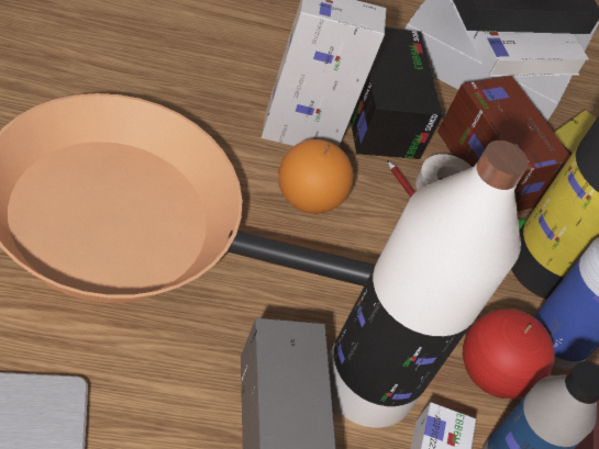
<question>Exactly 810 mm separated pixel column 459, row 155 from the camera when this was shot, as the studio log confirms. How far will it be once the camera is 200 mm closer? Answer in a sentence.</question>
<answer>It works out to 610 mm.</answer>
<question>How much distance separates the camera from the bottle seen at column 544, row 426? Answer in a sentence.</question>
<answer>The depth is 584 mm.</answer>
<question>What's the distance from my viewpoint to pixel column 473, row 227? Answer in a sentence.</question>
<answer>It's 503 mm away.</answer>
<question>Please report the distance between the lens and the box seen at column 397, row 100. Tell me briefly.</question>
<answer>764 mm.</answer>
